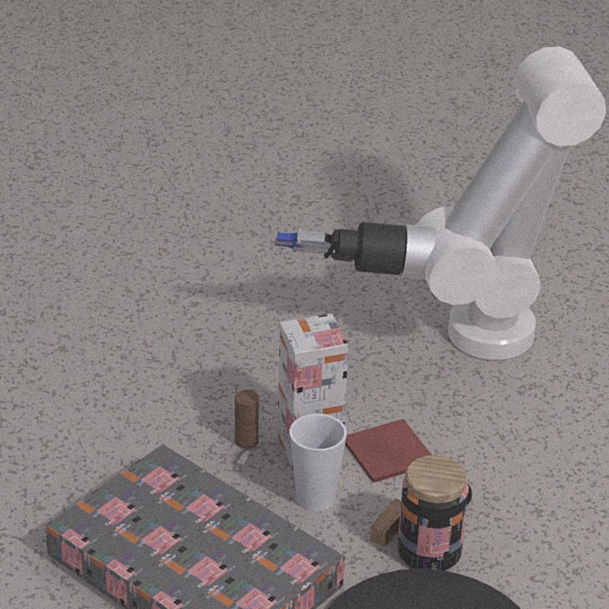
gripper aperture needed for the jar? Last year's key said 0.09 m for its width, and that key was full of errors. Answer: The jar: about 0.08 m.
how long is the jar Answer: I'd say 0.14 m.
